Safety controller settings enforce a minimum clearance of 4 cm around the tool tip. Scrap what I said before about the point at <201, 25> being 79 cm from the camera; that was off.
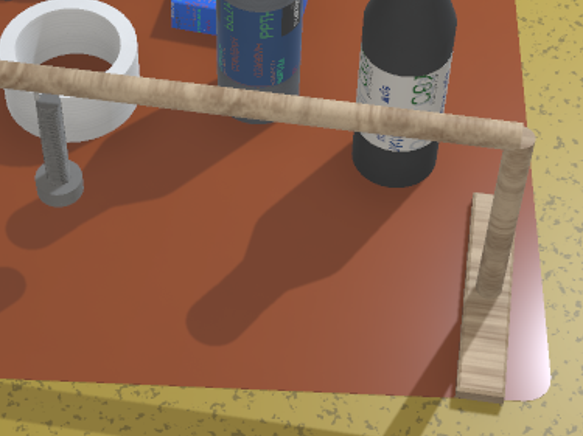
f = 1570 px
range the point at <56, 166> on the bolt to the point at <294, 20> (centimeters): 20
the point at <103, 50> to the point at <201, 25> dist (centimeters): 8
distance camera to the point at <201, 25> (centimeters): 118
